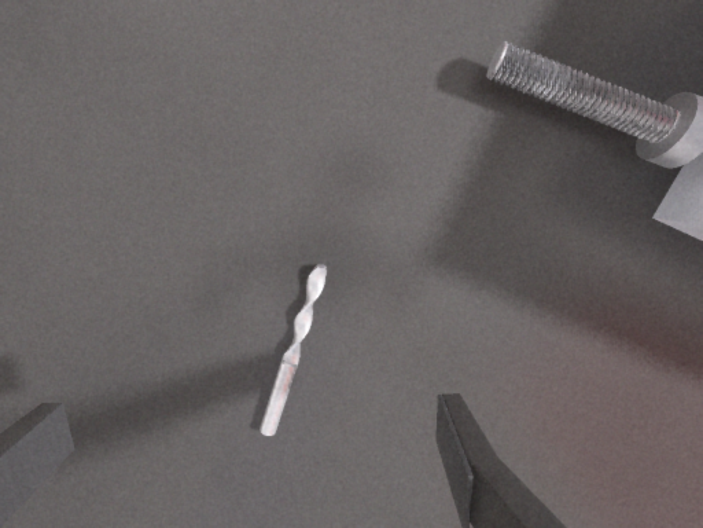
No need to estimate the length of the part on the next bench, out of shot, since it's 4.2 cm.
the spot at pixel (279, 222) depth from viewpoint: 15.3 cm
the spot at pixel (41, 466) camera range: 10 cm
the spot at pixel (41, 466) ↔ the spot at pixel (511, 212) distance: 16.5 cm
